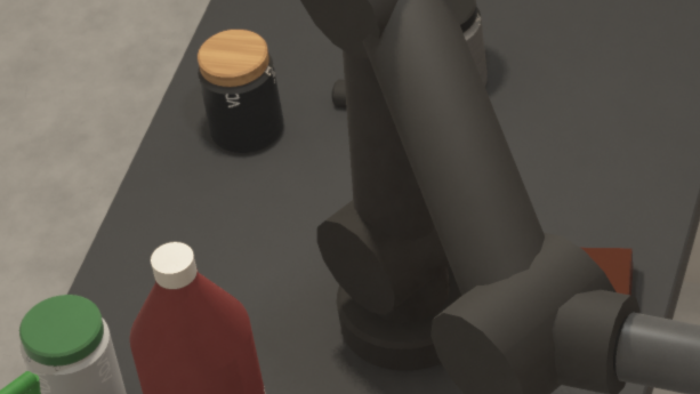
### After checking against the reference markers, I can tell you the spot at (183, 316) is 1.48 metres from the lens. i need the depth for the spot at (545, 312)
1.42 metres.

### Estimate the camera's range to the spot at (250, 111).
The depth is 1.86 metres.

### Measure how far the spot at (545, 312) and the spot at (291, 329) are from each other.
Straight line: 0.38 metres.

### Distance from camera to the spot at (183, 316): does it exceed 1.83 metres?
no

